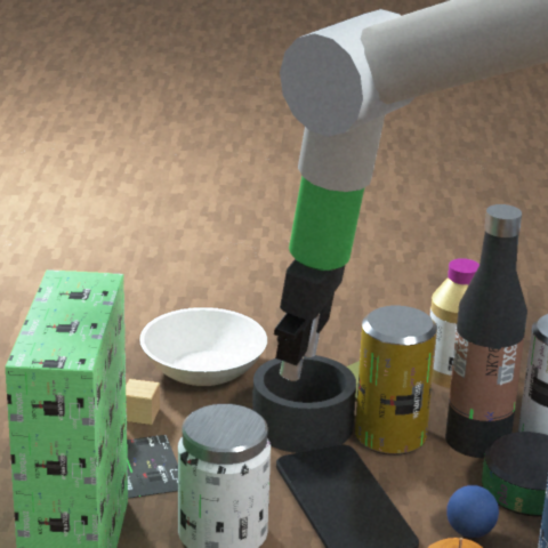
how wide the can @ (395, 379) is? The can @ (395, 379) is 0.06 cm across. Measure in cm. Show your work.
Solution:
0.06 cm can't be right, so I'll go by the picture.
Distance ~ 126.8 cm
Opposite edges: (359, 377), (431, 383)
Apparent size = sqrt((431 - 359)**2 + (383 - 377)**2) = 72 px
Focal length ~ 1440 px
Real size = distance * apparent size / focal length = 126.8 * 72 / 1440 = 6.3 cm
